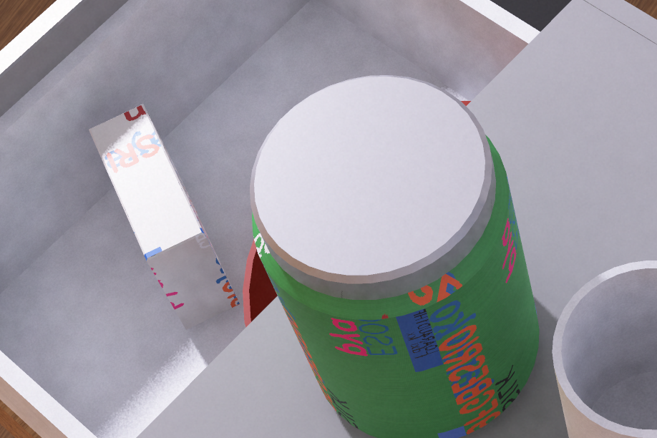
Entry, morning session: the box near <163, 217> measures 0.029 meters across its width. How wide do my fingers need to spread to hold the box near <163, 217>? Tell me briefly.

0.029 meters wide.

